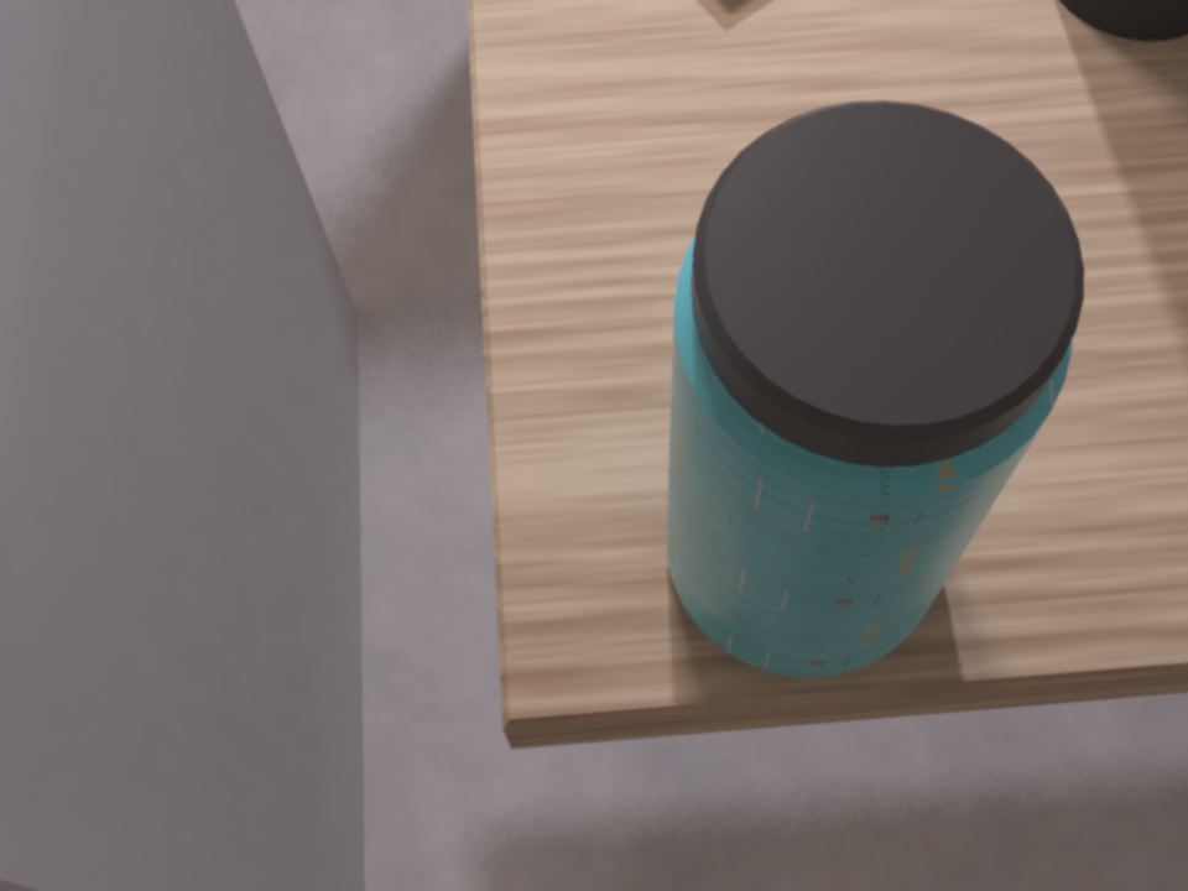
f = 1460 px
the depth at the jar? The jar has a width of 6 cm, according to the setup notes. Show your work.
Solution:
Actual size = 6.0 cm (as stated)
Endpoints: (673, 322), (1024, 453)
Size in the image = sqrt((1024 - 673)**2 + (453 - 322)**2) = 375 px
Distance = focal length * actual size / size in the image = 1460 * 6.0 / 375 = 23.4 cm
